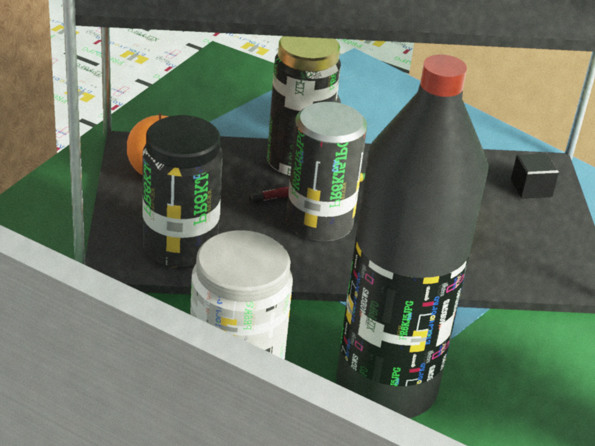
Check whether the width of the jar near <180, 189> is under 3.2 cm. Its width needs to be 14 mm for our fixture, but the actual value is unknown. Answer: No.
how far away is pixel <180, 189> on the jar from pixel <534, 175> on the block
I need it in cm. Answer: 38.4
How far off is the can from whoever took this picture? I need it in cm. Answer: 109.1
